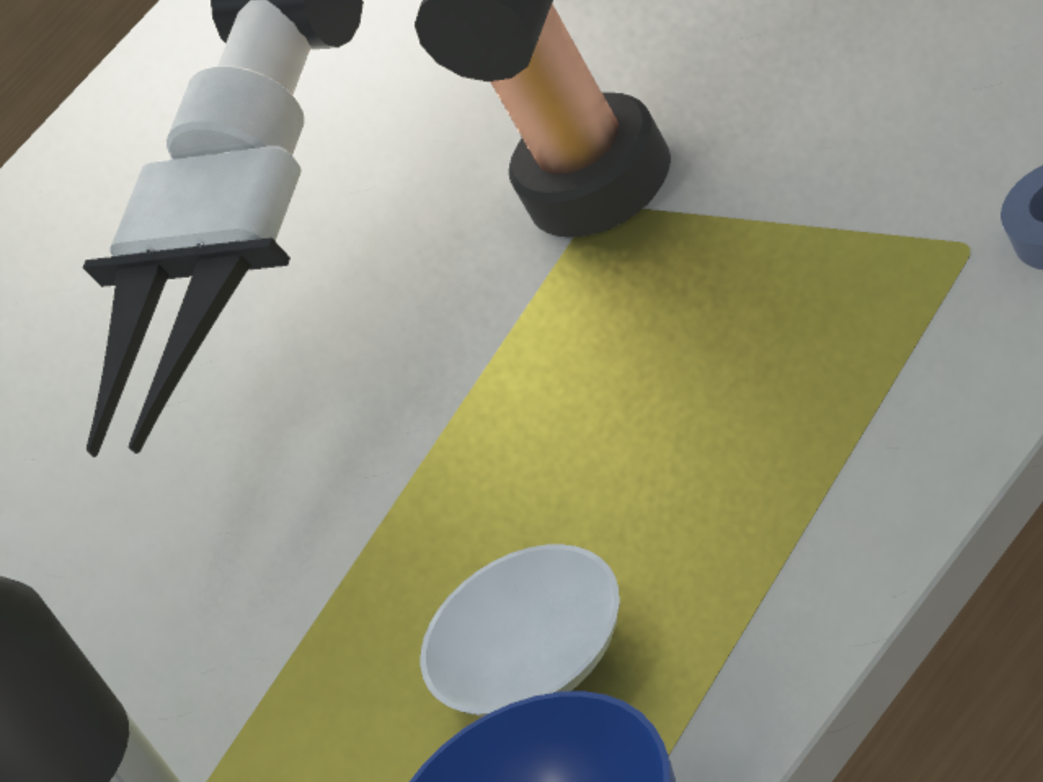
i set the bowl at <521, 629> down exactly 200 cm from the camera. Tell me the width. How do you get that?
Depth ≈ 200.0 cm (given)
Endpoints: (422, 656), (618, 599)
Size in the image = √((618 - 422)² + (656 - 599)²) = 204 px
Focal length ≈ 3990 px
Real size = depth · size in the image / focal length = 200.0 · 204 / 3990 = 10.2 cm
